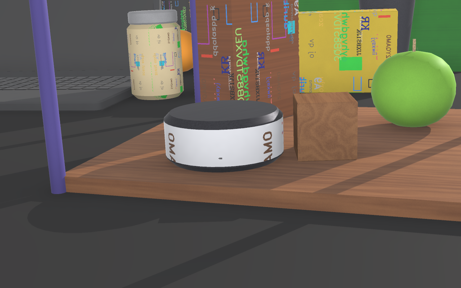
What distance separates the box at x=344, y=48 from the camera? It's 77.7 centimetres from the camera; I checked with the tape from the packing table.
77.7 centimetres
